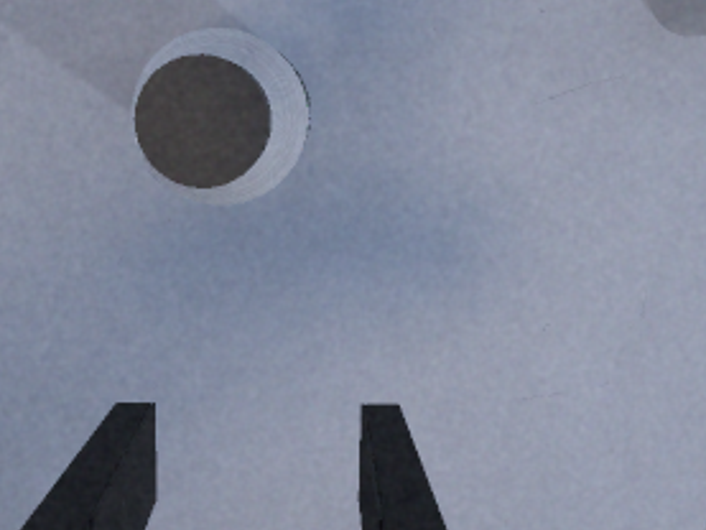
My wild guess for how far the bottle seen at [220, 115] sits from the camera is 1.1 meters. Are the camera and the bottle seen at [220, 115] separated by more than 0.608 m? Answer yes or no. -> no
